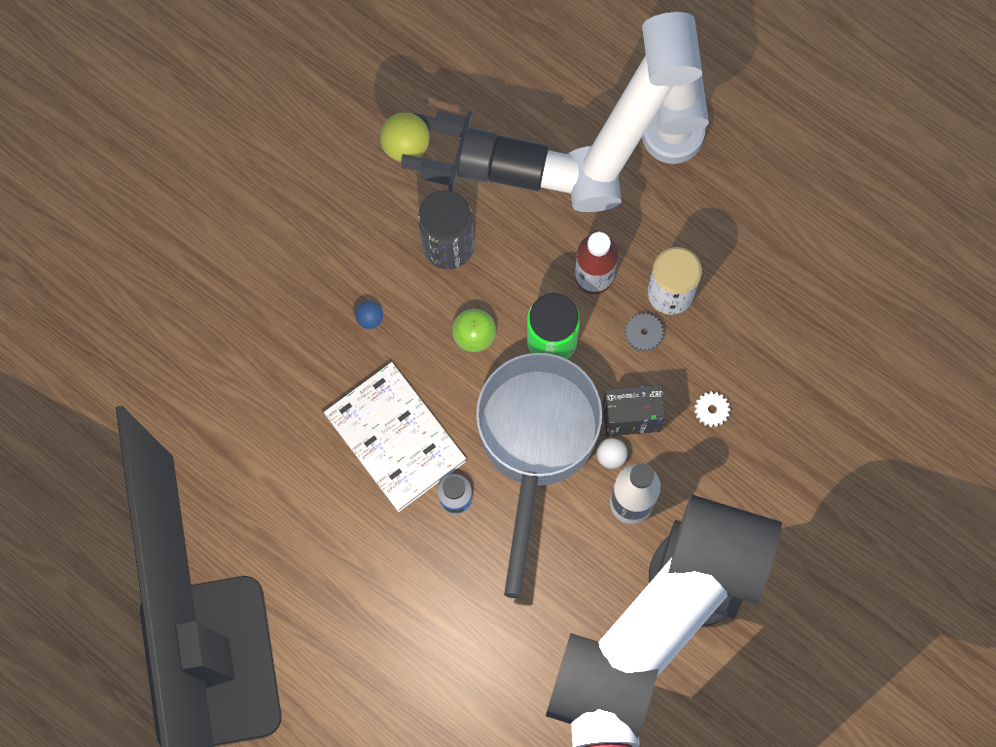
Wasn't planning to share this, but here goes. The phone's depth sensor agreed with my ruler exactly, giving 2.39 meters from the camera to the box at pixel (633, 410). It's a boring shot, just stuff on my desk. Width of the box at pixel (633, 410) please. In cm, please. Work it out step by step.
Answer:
Depth = 239.0 cm (your figure)
Endpoints: (604, 412), (663, 408)
Size in the image = sqrt((663 - 604)^2 + (412 - 408)^2) = 59 px
Focal length ≈ 1890 px
Physical size = depth * size in the image / focal length = 239.0 * 59 / 1890 = 7.5 cm
